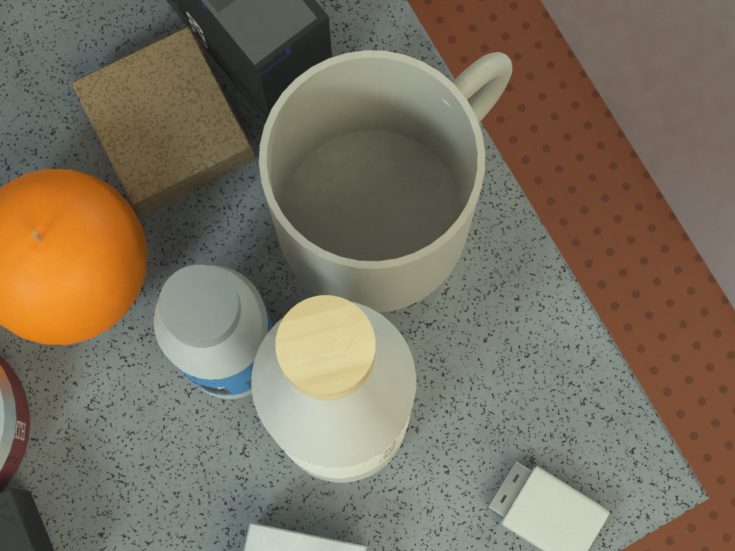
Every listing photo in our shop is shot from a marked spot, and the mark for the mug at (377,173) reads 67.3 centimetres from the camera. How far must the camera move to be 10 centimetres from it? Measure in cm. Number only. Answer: 57.3
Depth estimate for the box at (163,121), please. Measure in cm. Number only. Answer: 65.6
